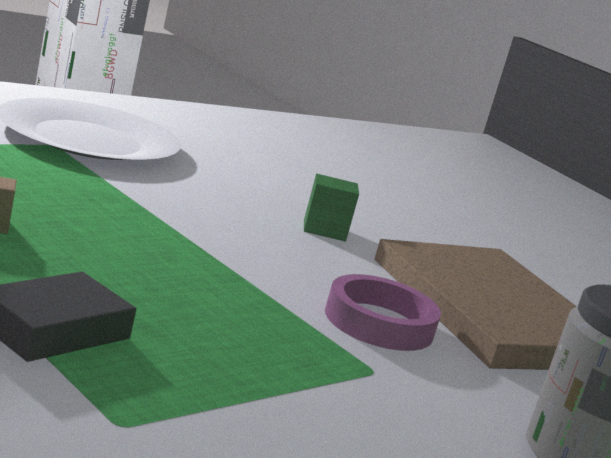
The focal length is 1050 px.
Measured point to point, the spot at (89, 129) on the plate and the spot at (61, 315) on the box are 54 centimeters apart.
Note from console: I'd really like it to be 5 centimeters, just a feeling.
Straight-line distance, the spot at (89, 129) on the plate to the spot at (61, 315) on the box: 54 centimeters.
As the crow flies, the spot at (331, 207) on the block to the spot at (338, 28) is 361 centimeters.
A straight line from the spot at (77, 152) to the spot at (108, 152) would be 4 centimeters long.
